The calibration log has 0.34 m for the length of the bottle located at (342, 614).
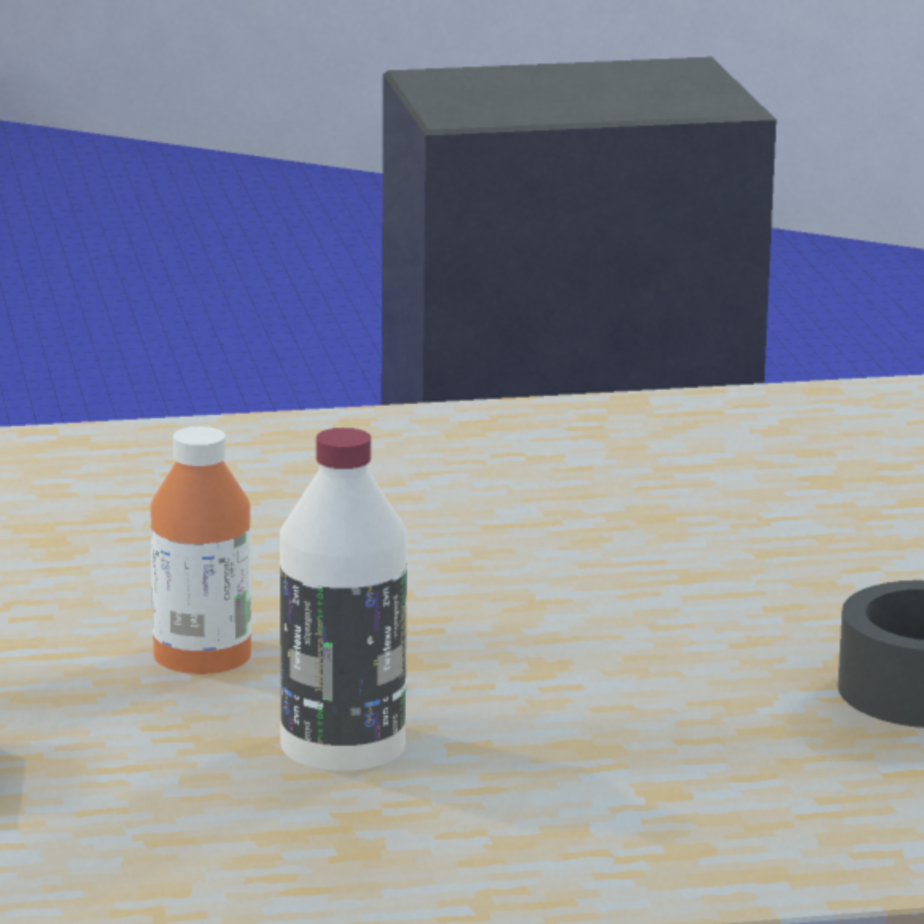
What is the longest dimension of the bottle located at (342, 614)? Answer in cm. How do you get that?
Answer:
Real size = 34.0 cm, as given
So the length is 34.0 cm.
